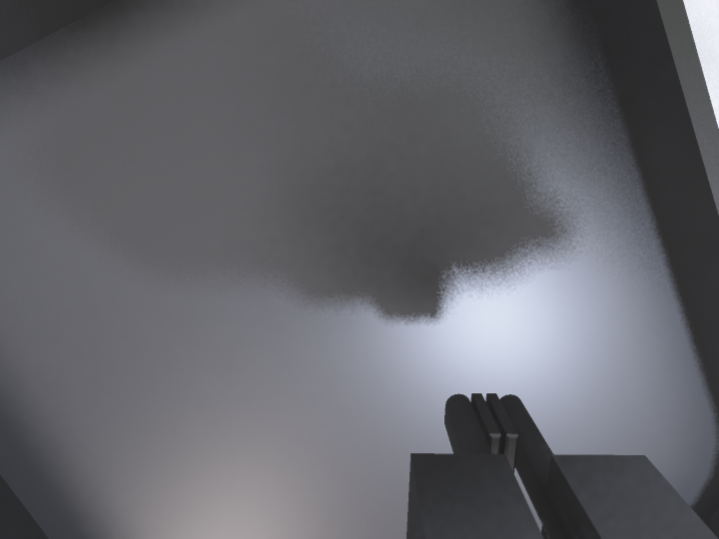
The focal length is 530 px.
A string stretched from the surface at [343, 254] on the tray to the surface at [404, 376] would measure 1.6 in.
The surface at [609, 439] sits 6.5 in from the camera.
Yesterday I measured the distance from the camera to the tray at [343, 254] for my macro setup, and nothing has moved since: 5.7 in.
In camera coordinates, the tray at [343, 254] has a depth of 5.7 in.
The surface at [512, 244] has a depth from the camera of 5.7 in.
